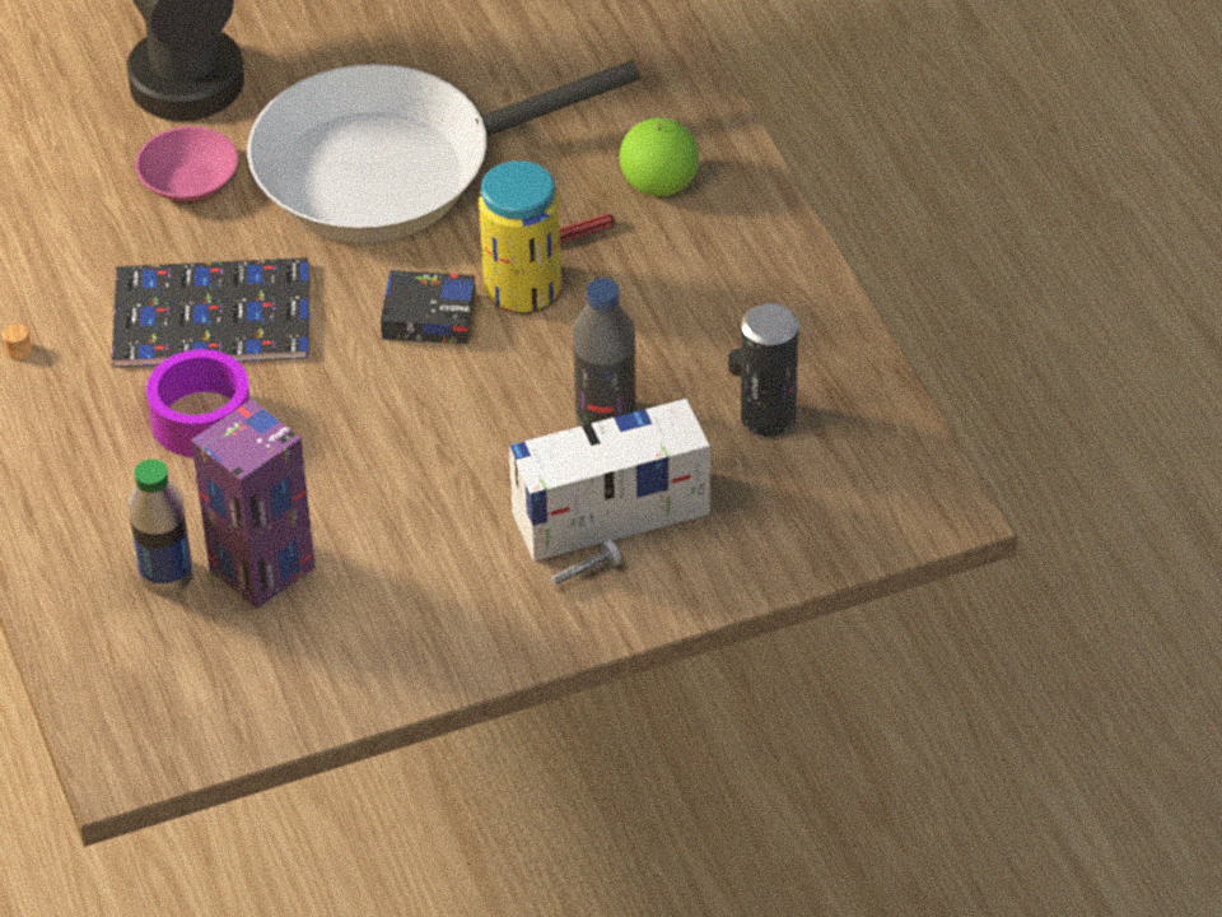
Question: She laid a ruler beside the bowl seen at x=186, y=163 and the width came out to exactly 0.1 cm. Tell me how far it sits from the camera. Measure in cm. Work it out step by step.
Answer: 0.1 cm can't be right, so I'll go by the picture.
Real span: about 10.1 cm
Edge pixels: (135, 163), (236, 163)
Span in pixels = 236 - 135 = 101 px
Focal length: about 3980 px
Distance = focal length * real span / span in pixels = 3980 * 10.1 / 101 = 398.0 cm
